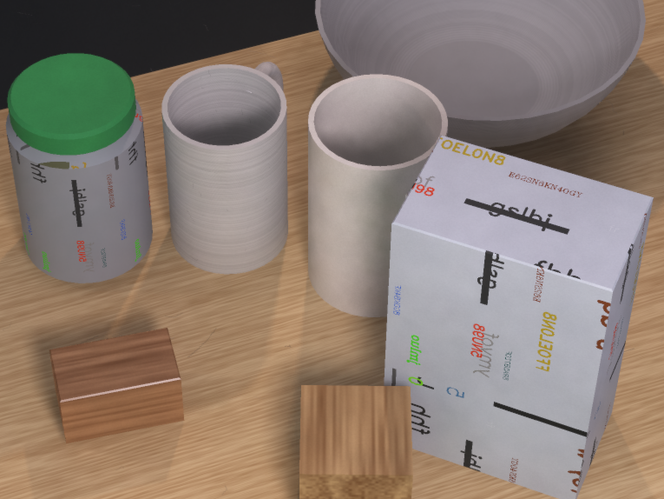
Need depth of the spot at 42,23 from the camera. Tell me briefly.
About 119.3 cm from the camera.
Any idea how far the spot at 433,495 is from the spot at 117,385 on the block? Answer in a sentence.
I get 16.8 cm.
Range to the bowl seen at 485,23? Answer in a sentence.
The bowl seen at 485,23 sits about 118.1 cm away.
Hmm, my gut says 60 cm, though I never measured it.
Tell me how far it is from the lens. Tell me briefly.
Approximately 118.1 cm.
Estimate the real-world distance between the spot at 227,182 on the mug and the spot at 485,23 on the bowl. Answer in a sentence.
It's about 26.3 cm.
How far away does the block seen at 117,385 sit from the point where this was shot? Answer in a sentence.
That's 94.6 cm.
